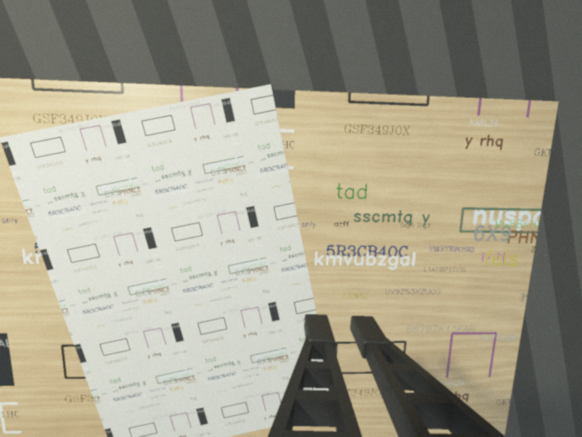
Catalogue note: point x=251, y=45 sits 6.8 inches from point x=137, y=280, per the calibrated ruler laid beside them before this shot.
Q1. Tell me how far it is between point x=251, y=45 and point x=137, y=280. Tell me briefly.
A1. The 3D distance between point x=251, y=45 and point x=137, y=280 comes to 6.8 inches.

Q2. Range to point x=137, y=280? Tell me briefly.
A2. The distance from the camera to point x=137, y=280 is 7.3 inches.

